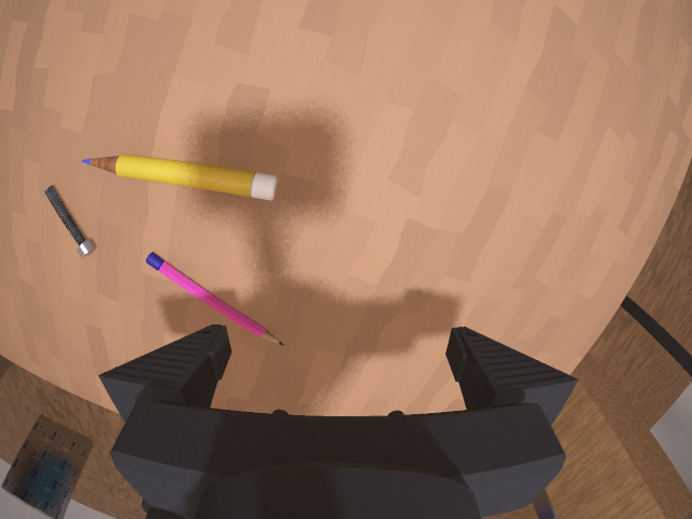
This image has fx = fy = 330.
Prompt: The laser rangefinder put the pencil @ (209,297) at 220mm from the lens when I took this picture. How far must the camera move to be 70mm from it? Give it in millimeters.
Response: That would be 150mm.

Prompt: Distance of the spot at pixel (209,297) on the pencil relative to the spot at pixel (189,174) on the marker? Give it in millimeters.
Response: The distance from the spot at pixel (189,174) on the marker to the spot at pixel (209,297) on the pencil is 89mm.

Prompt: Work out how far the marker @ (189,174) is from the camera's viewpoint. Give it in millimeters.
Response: The camera depth at the marker @ (189,174) is 174mm.

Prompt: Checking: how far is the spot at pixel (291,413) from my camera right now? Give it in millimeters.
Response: The camera is separated from the spot at pixel (291,413) by 293mm.

